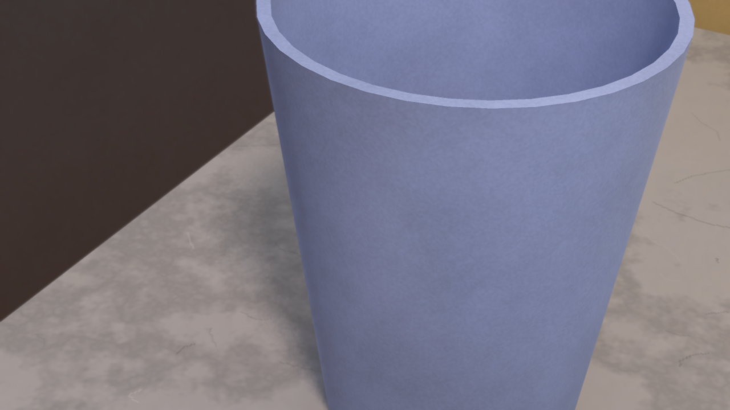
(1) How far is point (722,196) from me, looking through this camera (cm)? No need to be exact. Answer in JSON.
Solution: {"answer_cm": 40}
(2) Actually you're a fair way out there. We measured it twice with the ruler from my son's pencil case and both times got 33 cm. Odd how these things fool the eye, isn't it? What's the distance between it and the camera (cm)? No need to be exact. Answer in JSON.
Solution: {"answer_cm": 33}
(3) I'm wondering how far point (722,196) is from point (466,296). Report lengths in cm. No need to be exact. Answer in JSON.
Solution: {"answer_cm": 14}
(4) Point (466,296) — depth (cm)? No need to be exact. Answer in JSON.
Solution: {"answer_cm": 21}
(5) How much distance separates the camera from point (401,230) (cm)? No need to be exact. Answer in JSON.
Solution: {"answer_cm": 20}
